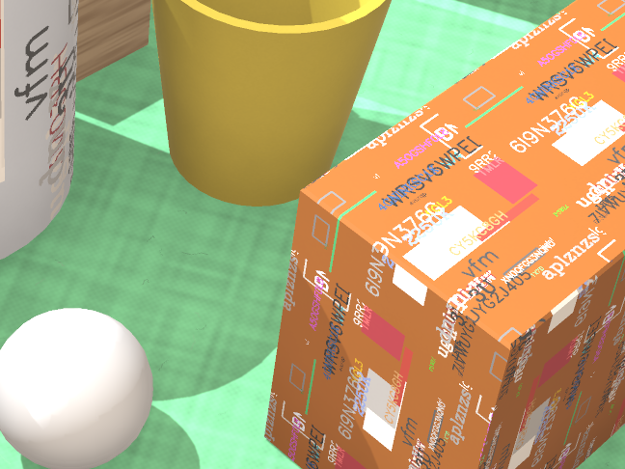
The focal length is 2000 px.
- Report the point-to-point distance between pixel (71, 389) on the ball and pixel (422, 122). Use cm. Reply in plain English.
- Roughly 10.4 cm.
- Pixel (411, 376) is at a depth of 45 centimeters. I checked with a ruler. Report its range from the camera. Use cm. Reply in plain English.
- Depth: 45 cm.
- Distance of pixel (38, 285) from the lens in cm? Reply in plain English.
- Depth: 53.8 cm.
